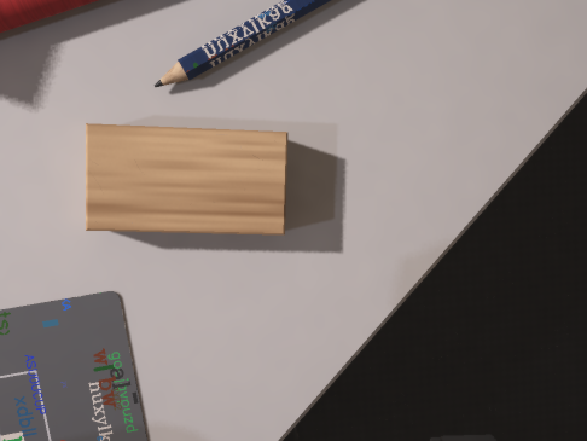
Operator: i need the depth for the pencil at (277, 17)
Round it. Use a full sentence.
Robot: The z-distance from the camera to the pencil at (277, 17) is 18 centimetres.
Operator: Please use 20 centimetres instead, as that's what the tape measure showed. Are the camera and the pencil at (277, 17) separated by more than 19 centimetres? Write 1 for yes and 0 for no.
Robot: 1
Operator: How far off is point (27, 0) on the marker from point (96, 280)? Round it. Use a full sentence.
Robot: The 3D distance between point (27, 0) on the marker and point (96, 280) comes to 10 centimetres.
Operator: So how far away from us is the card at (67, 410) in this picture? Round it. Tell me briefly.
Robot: The depth at the card at (67, 410) is 20 centimetres.
